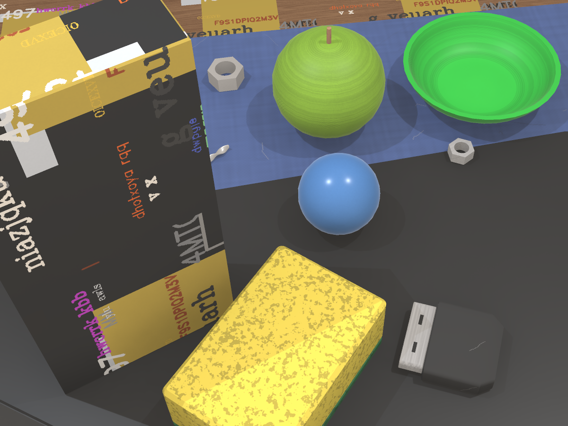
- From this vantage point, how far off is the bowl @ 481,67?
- 514 mm.
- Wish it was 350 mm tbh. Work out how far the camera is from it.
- 514 mm.
